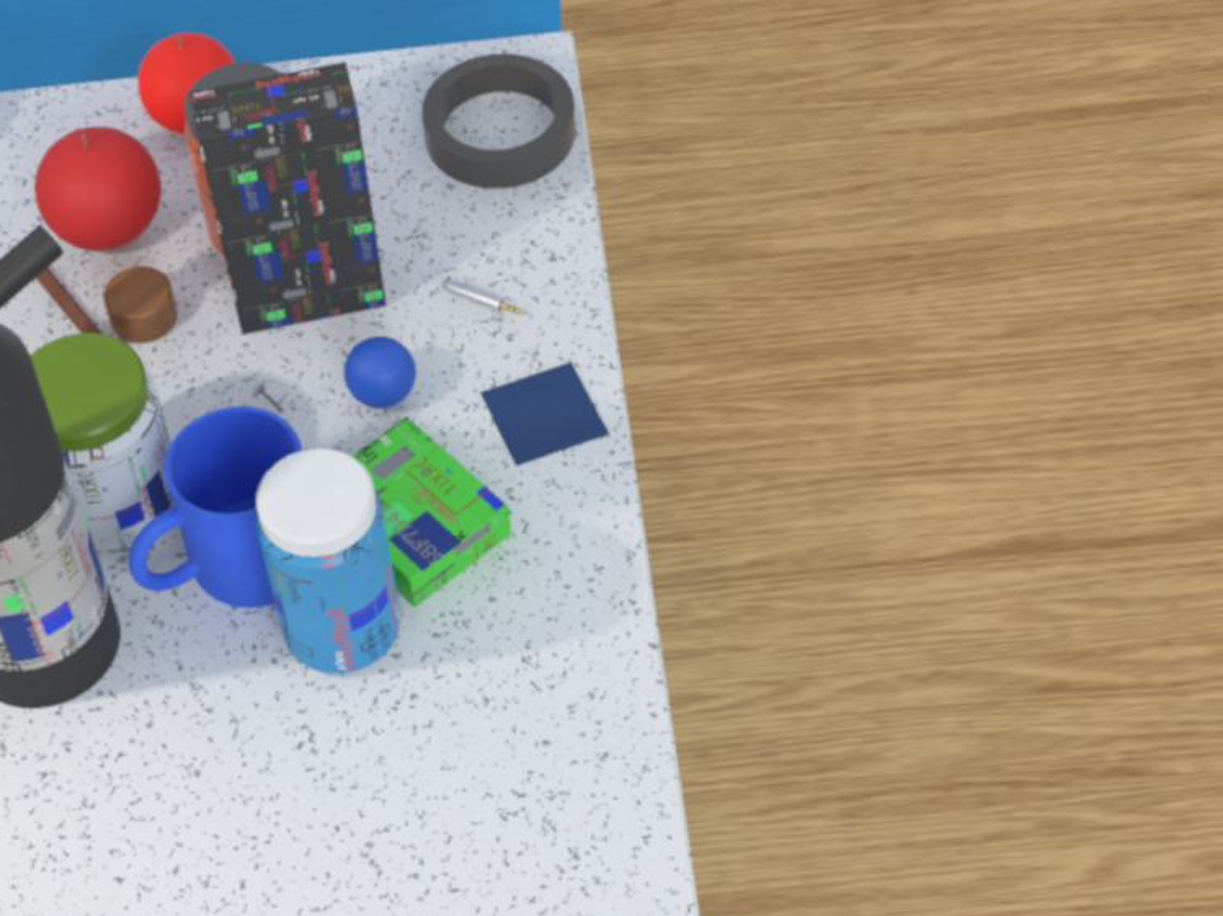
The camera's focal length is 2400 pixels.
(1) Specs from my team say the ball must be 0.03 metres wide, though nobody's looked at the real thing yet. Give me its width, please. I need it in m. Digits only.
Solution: 0.04
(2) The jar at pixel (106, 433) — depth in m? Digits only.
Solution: 1.3
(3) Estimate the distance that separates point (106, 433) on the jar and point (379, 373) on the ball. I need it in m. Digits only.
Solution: 0.18
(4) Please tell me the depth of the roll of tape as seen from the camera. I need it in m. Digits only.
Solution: 1.51
